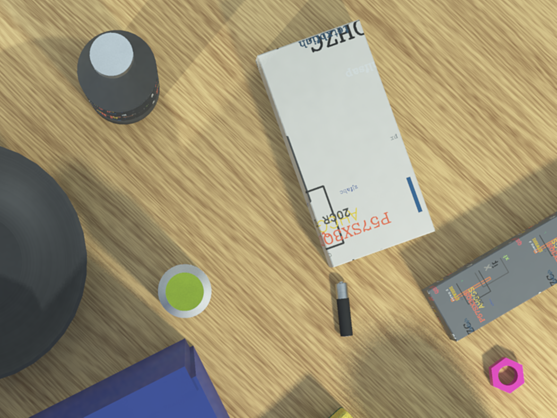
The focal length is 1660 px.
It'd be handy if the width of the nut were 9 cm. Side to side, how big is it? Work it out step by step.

Distance from the camera: about 136.1 cm
Endpoints: (488, 367), (523, 382)
Size in pixels = sqrt((523 - 488)^2 + (382 - 367)^2) = 38 px
Real size = distance from the camera * size in pixels / focal length = 136.1 * 38 / 1660 = 3.1 cm
